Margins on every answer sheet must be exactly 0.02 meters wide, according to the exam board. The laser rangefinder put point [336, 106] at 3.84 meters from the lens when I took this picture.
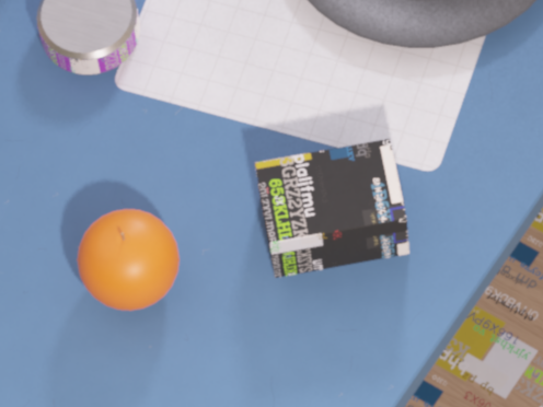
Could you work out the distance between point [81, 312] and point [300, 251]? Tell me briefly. Straight line: 0.24 meters.
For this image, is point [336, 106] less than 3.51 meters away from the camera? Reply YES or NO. NO.
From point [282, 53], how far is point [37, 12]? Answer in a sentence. It comes to 0.26 meters.
